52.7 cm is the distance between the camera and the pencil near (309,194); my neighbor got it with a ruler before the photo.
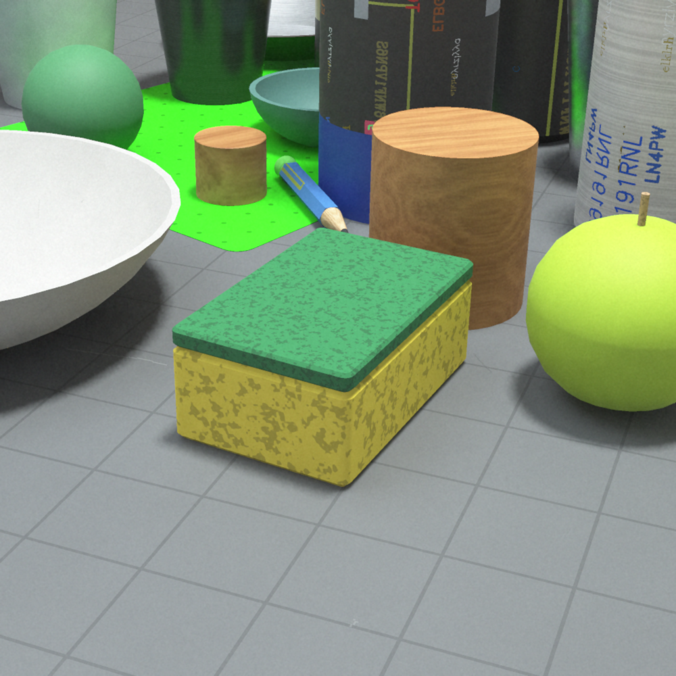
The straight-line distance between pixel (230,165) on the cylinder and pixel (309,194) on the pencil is 3.7 cm.
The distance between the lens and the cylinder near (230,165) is 53 cm.
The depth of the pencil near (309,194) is 52.7 cm.
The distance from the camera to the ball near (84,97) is 54.5 cm.
